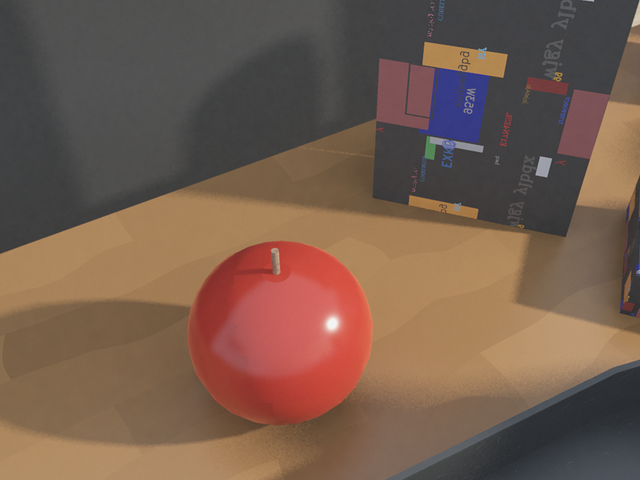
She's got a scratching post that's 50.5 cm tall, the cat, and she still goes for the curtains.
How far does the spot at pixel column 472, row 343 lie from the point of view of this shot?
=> Around 29.2 cm.
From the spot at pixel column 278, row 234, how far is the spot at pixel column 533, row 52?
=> About 14.4 cm.
